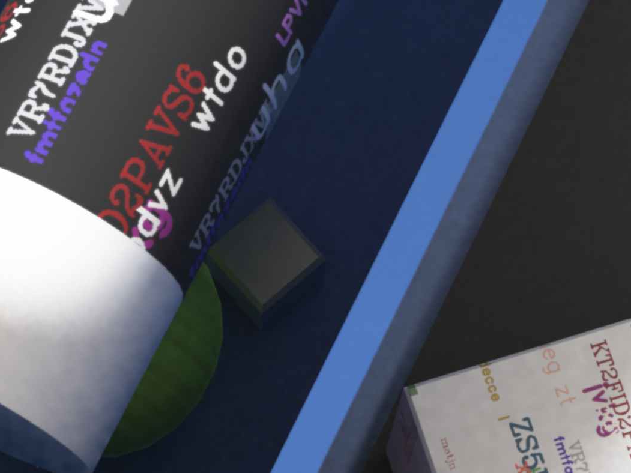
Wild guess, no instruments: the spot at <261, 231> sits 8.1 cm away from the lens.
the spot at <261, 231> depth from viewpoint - 53 cm.
